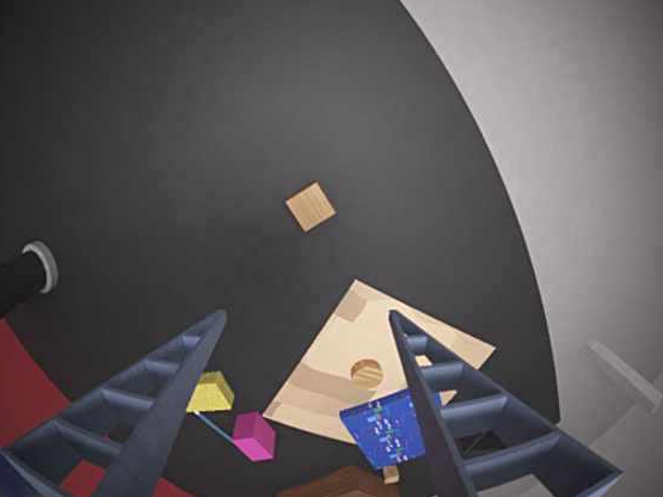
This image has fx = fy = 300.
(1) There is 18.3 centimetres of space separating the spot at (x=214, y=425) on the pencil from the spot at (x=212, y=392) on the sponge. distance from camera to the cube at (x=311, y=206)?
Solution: About 41.5 centimetres.
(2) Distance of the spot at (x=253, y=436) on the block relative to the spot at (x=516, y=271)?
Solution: About 64.9 centimetres.
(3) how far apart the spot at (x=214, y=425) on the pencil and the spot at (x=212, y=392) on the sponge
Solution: 18.3 centimetres.
